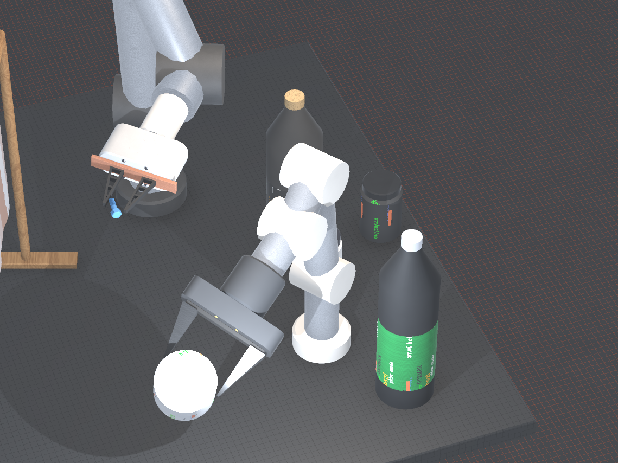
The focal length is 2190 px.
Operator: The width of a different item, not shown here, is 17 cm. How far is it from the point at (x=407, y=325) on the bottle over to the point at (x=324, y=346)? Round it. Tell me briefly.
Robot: Looks like 21 cm.
